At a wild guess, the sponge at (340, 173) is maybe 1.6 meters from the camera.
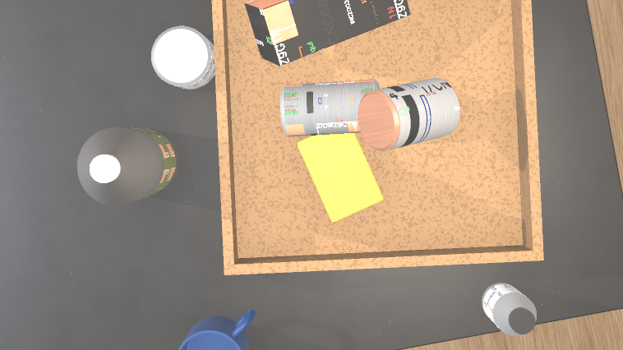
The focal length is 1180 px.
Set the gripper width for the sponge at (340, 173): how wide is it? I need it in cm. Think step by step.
Depth ≈ 151.8 cm
Opposite edges: (314, 182), (366, 159)
Size in pixels = √((366 − 314)² + (182 − 159)²) = 57 px
Real size = depth × size in pixels / focal length = 151.8 × 57 / 1180 = 7.3 cm
